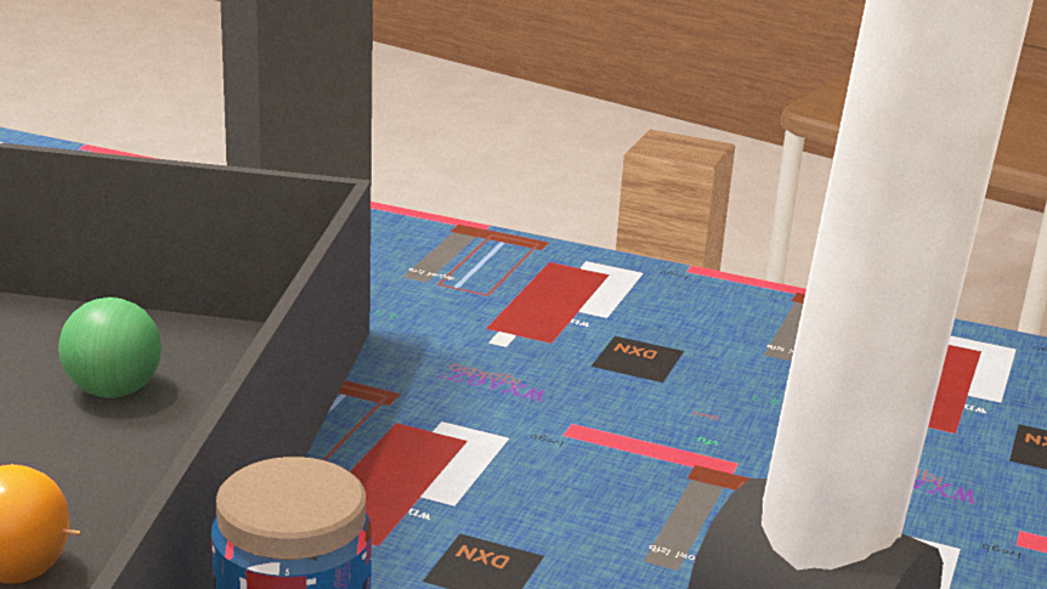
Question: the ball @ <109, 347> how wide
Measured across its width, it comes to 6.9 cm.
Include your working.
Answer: Physical size = 6.9 cm, as given
Answer: 6.9 cm
